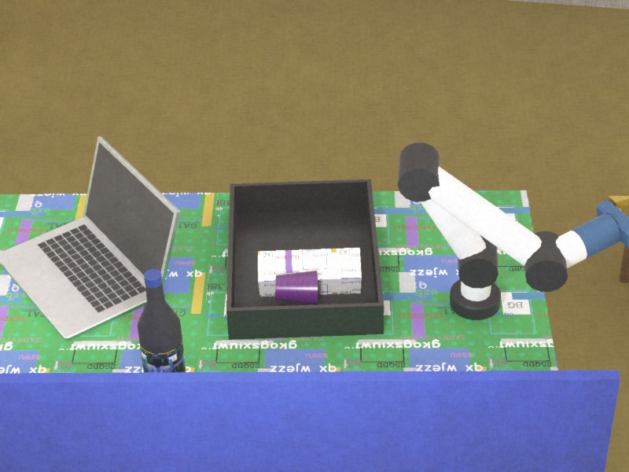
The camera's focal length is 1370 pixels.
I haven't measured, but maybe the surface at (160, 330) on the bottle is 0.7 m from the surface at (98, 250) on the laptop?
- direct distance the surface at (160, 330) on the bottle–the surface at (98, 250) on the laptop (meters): 0.5
